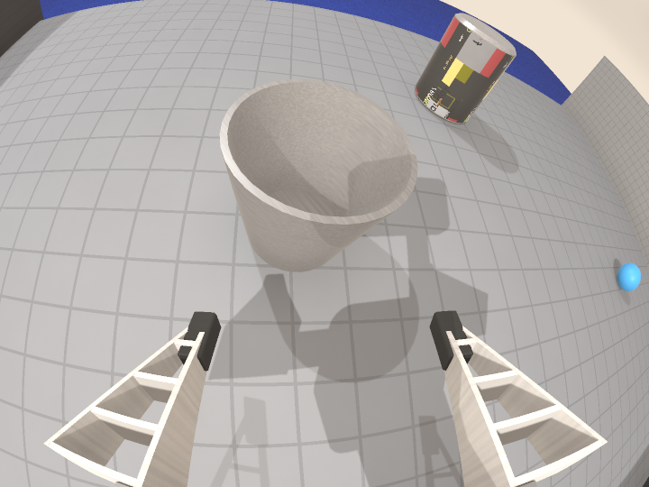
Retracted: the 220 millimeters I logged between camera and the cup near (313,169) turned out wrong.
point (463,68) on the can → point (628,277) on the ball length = 345 millimeters
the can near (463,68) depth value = 232 millimeters
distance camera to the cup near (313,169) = 180 millimeters
